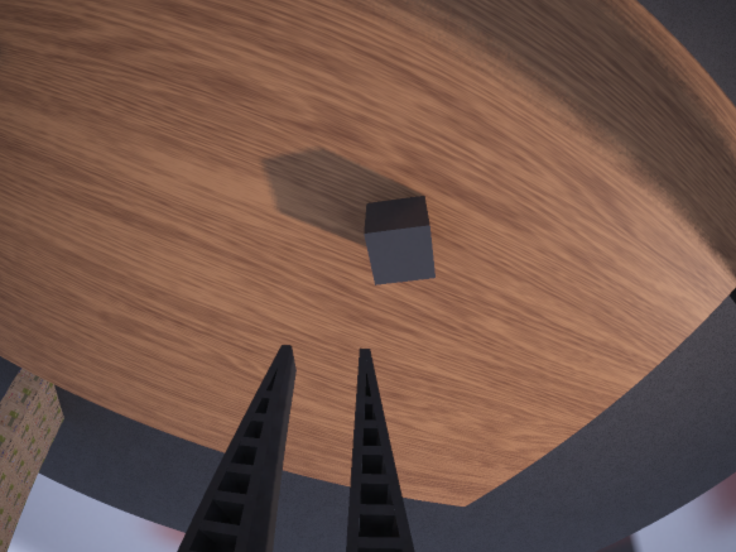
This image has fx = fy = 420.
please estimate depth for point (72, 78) approximately 200 mm
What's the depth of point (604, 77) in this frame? approximately 194 mm
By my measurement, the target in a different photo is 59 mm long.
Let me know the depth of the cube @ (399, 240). approximately 227 mm
